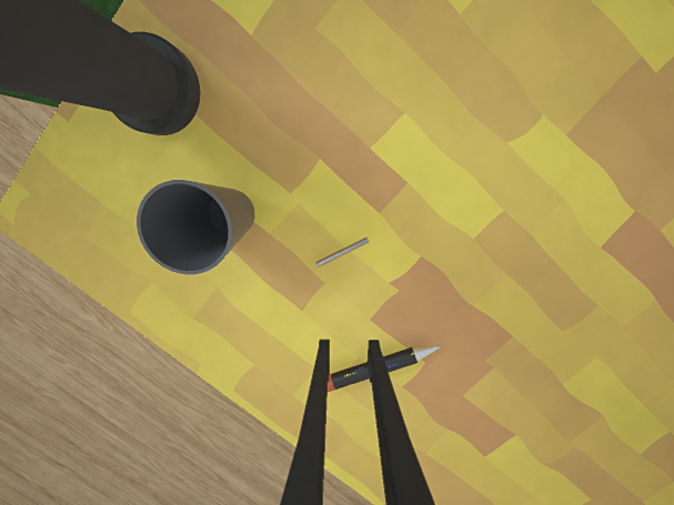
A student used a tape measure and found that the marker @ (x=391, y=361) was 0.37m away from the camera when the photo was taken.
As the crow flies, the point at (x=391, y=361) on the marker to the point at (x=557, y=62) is 0.349m.
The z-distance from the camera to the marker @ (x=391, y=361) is 0.37m.
